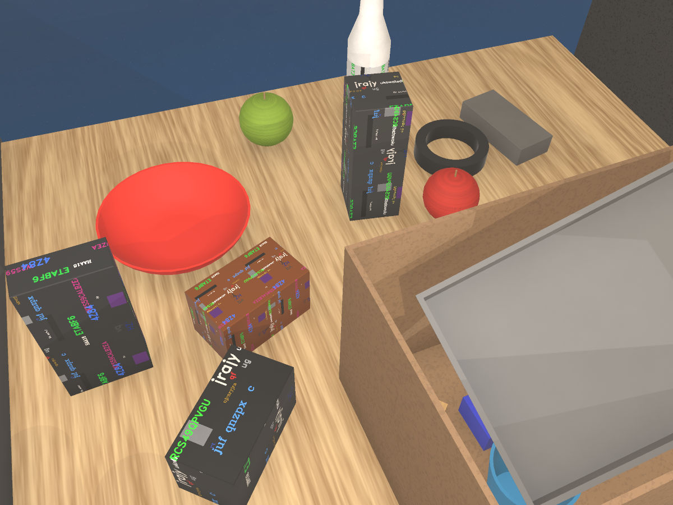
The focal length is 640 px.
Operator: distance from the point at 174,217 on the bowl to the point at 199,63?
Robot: The distance from the point at 174,217 on the bowl to the point at 199,63 is 1701 mm.
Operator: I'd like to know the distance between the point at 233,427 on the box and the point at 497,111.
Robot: In the real scene, the point at 233,427 on the box and the point at 497,111 are separated by 631 mm, point to point.
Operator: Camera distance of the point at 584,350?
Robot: Measured from the camera, the point at 584,350 is 543 mm away.
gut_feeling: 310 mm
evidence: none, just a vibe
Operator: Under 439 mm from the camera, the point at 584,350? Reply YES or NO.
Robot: NO
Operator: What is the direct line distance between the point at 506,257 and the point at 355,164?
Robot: The straight-line distance between the point at 506,257 and the point at 355,164 is 272 mm.
